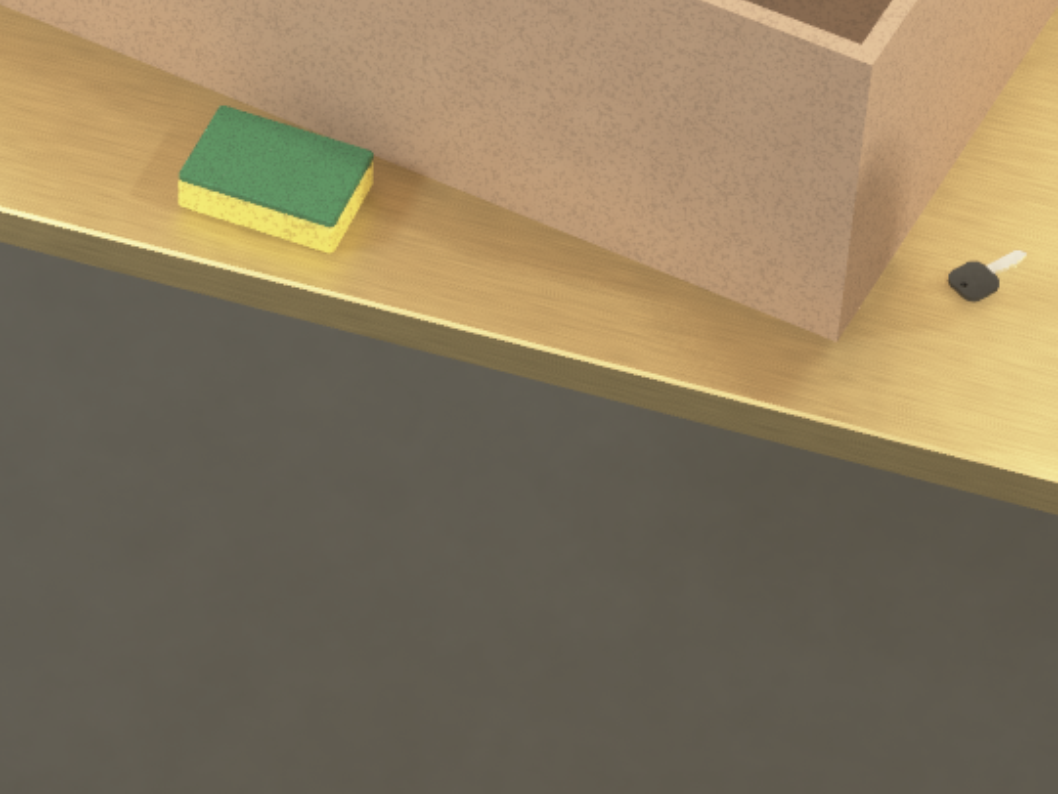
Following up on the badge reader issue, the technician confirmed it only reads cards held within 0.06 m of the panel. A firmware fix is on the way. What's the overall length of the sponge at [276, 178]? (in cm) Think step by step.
Depth ≈ 313.1 cm
Endpoints: (192, 152), (360, 205)
Size in pixels = √((360 - 192)² + (205 - 152)²) = 176 px
Focal length ≈ 5440 px
True size = depth · size in pixels / focal length = 313.1 · 176 / 5440 = 10.1 cm
